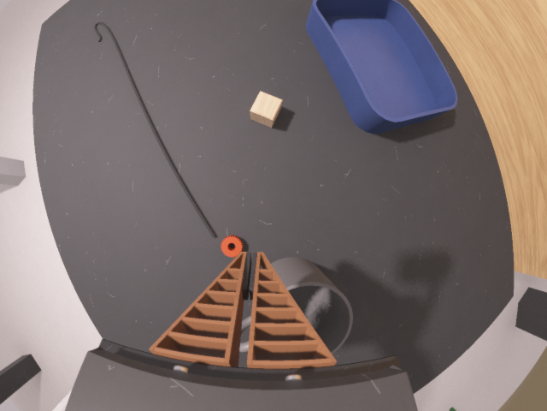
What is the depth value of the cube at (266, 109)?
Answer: 22.9 cm
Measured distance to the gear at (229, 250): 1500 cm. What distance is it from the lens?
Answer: It looks closer to 24.4 cm, so I'd double-check that 1500 cm.
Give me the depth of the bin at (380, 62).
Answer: 26.4 cm
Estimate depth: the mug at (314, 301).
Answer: 25.8 cm
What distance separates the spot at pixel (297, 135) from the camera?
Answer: 25.9 cm
